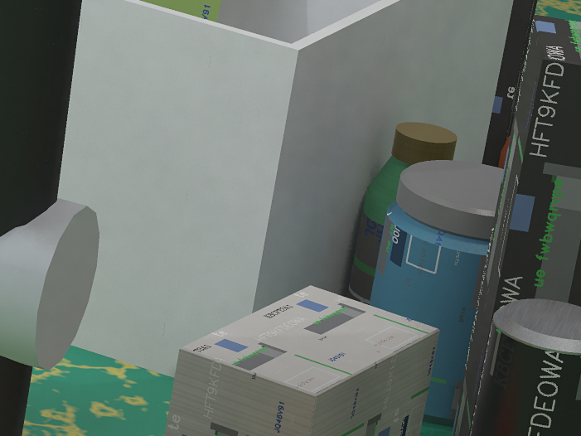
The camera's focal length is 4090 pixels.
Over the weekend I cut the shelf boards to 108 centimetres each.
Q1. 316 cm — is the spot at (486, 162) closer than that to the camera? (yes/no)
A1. Yes.

